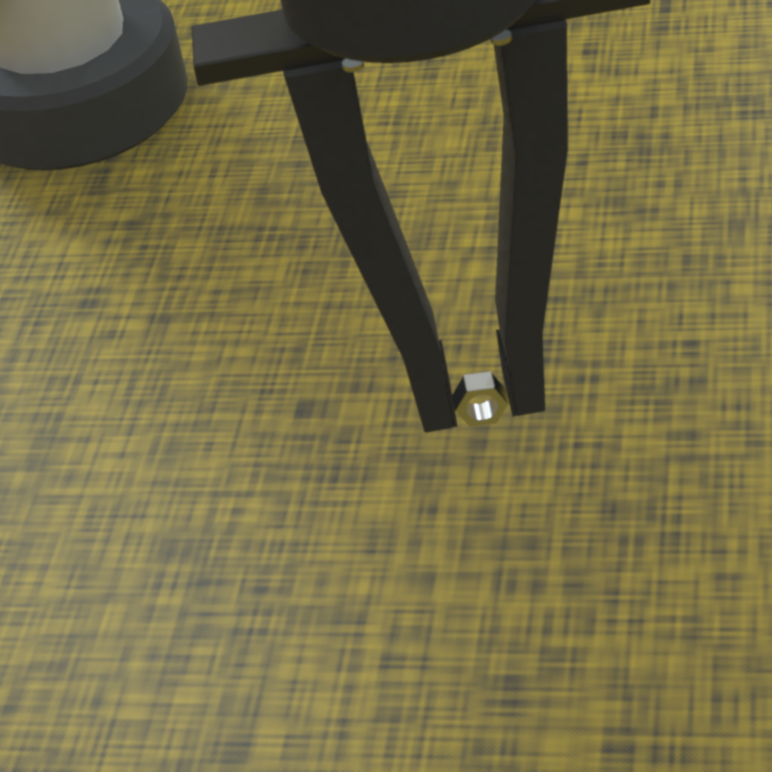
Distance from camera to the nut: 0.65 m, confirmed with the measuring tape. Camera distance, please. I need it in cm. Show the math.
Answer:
Distance from the camera = 65.0 cm (as stated)
Answer: 65.0 cm
